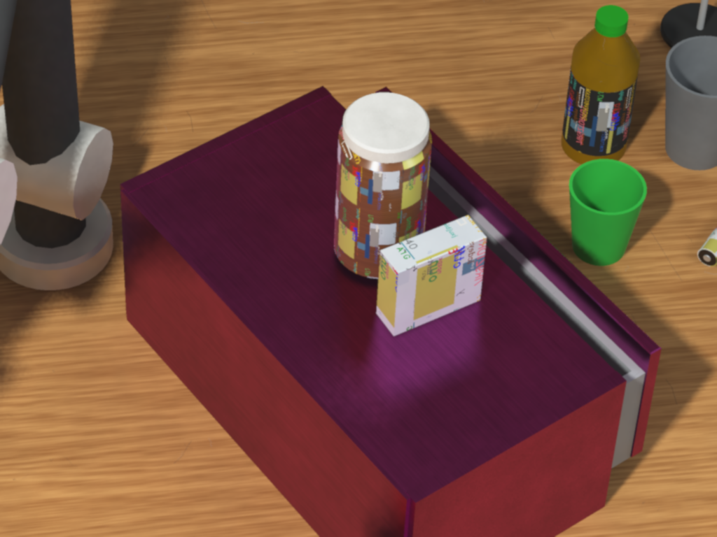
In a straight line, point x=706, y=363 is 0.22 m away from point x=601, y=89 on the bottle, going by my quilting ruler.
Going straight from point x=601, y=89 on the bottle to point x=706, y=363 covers 0.22 m.
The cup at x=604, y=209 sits 1.92 m from the camera.
